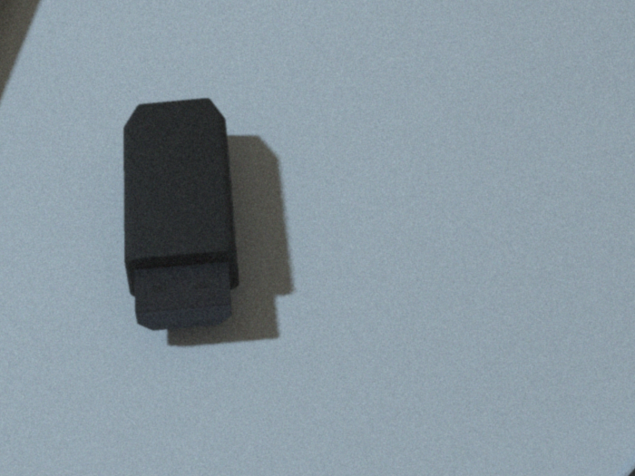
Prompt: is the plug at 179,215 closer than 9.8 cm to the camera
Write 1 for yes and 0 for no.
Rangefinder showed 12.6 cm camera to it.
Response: 0

